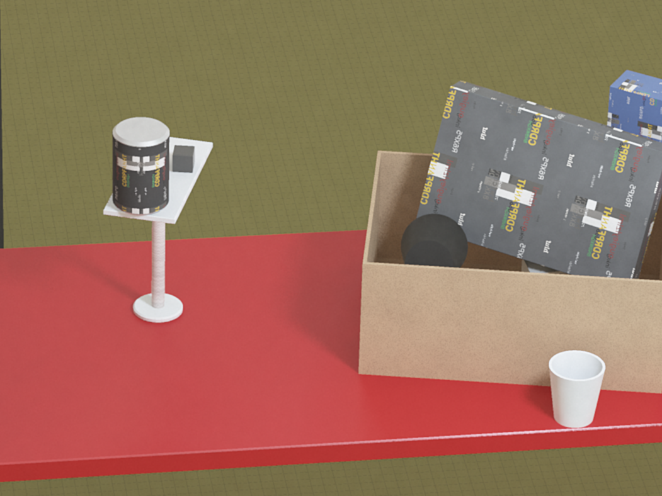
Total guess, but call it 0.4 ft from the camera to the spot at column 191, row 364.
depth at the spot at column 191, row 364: 17.8 ft
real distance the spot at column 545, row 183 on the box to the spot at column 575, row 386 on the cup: 1.1 ft
